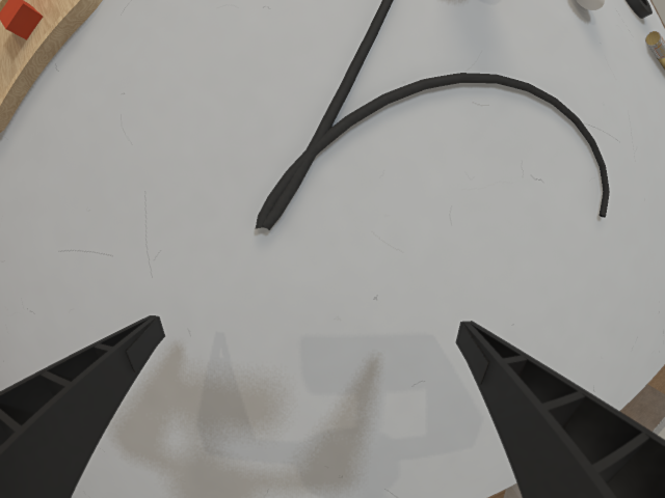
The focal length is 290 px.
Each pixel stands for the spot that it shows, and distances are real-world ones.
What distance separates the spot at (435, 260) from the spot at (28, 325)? 29.3 cm
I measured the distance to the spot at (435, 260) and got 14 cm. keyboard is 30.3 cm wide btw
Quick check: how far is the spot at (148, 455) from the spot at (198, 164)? 21.8 cm
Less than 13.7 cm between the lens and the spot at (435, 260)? no
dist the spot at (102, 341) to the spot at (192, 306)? 7.2 cm
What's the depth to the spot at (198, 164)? 12.8 cm
